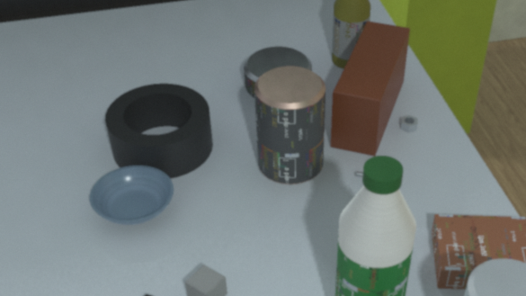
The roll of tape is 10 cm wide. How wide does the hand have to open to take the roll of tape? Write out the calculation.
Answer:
True size ~ 10.0 cm (as stated)
So the width is 10.0 cm.
